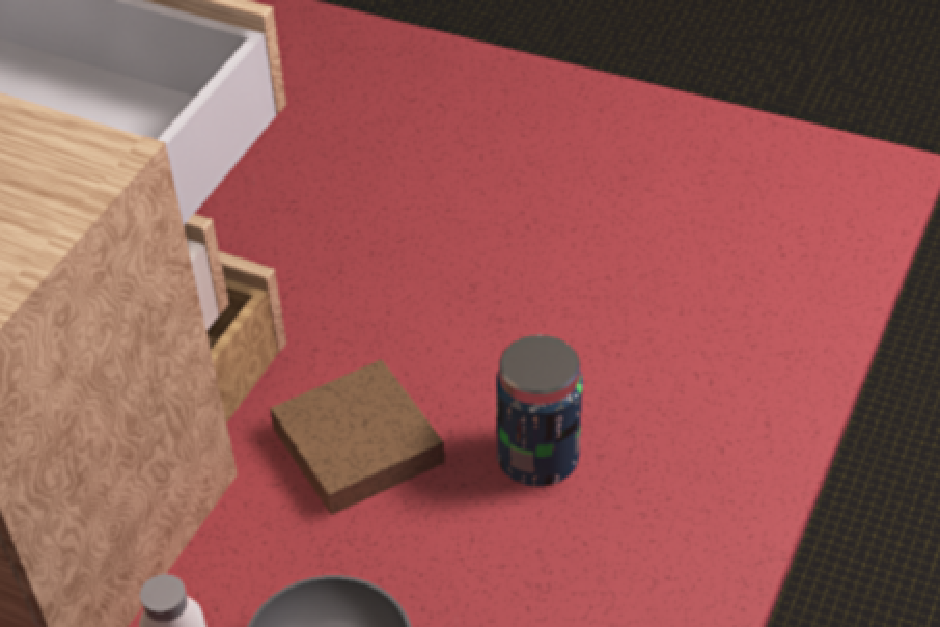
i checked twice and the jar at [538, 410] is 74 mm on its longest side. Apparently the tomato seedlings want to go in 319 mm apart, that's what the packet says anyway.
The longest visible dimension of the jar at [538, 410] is 74 mm.
